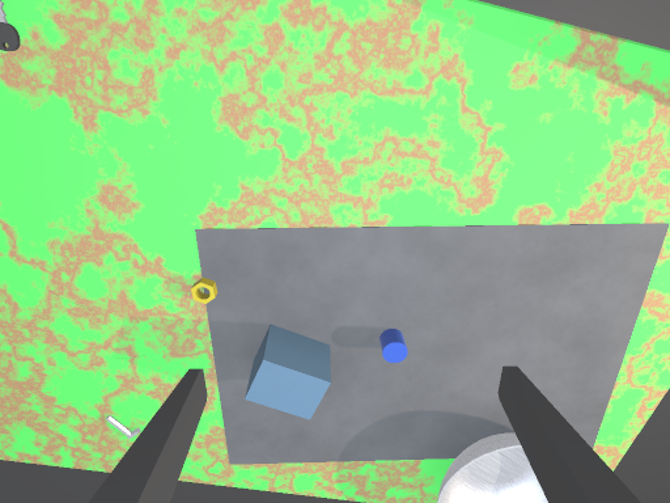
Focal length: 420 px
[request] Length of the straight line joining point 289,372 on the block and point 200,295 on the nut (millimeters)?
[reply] ~106 mm
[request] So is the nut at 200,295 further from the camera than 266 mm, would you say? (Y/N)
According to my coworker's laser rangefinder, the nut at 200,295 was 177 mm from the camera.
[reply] N
